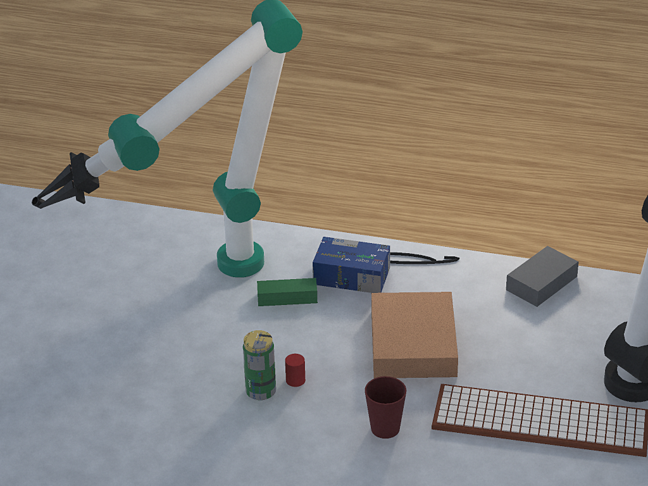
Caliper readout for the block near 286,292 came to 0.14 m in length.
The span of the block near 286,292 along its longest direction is 0.14 m.
